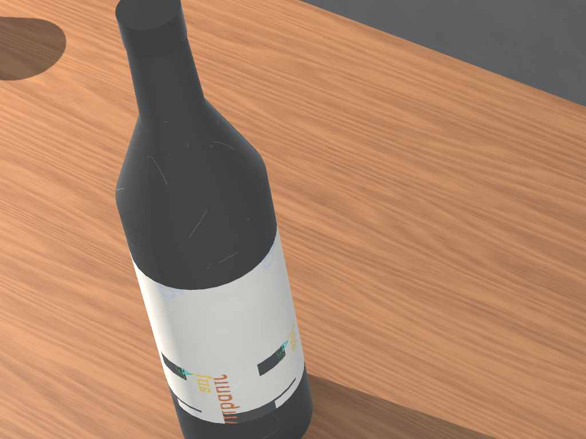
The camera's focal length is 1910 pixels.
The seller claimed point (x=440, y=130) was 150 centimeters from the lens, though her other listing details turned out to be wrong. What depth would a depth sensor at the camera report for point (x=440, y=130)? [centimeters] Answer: about 120.9 centimetres
